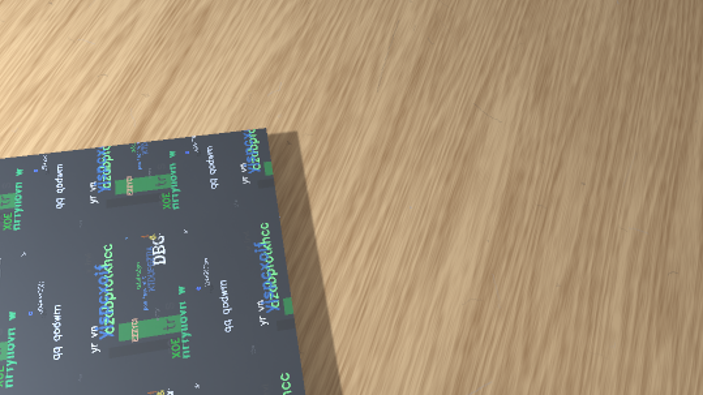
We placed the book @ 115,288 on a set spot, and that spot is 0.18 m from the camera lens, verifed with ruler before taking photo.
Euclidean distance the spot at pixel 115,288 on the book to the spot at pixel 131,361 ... 0.021 m
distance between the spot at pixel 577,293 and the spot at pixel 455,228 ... 0.041 m
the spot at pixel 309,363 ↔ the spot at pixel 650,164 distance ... 0.132 m
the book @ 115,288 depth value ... 0.18 m
